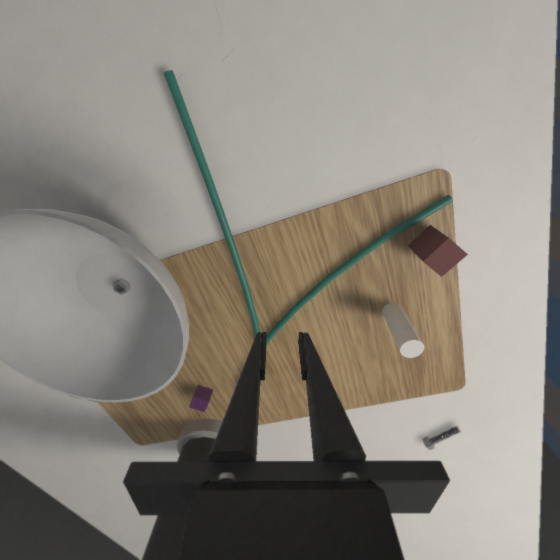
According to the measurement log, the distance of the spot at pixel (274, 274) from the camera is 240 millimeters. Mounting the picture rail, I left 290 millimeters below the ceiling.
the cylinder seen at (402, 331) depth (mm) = 213
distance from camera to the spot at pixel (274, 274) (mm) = 240
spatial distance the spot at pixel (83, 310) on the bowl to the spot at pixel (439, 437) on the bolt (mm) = 402
